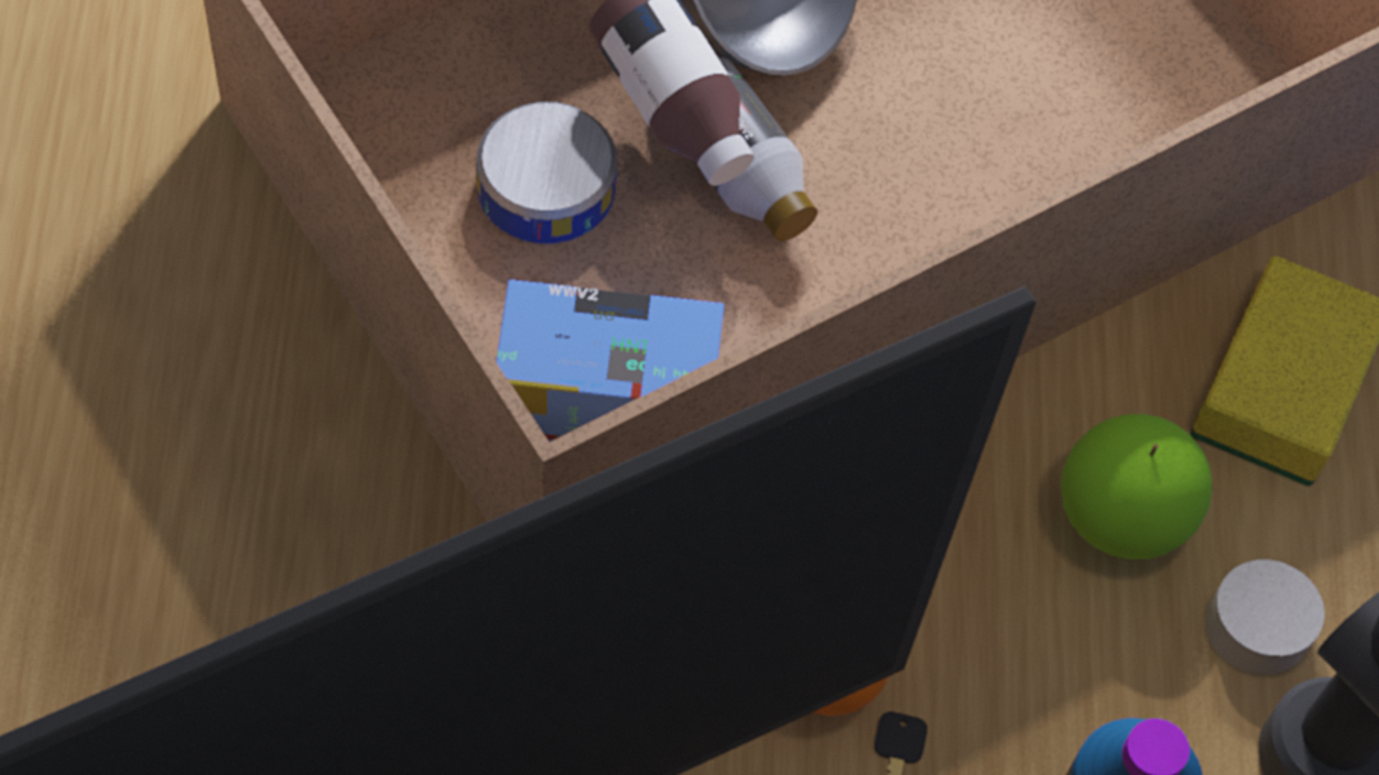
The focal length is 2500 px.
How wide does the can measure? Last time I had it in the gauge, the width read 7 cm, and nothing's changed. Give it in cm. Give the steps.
True size ≈ 7.0 cm (your figure)
Answer: 7.0 cm
